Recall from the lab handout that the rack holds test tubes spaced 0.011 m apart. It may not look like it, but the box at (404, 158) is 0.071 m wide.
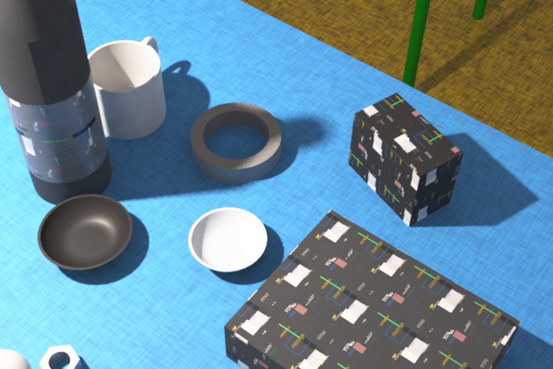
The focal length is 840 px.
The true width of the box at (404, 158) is 0.071 m.
